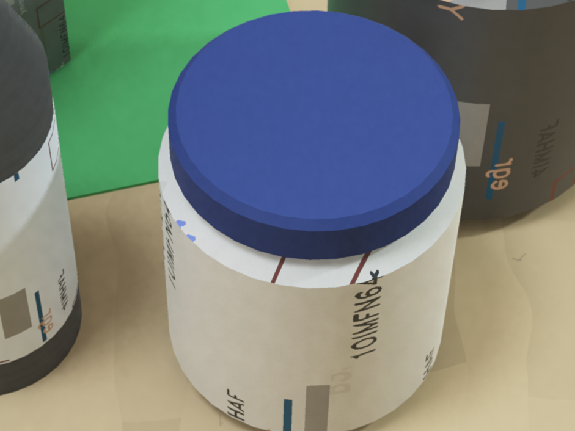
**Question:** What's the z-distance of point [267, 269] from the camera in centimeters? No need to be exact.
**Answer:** roughly 40 cm

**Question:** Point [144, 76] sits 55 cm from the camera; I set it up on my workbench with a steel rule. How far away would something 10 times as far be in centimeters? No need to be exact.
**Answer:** 550 cm

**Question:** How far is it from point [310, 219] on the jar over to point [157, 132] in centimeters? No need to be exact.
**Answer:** roughly 15 cm

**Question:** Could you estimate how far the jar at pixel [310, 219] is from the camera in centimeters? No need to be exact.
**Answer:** roughly 40 cm

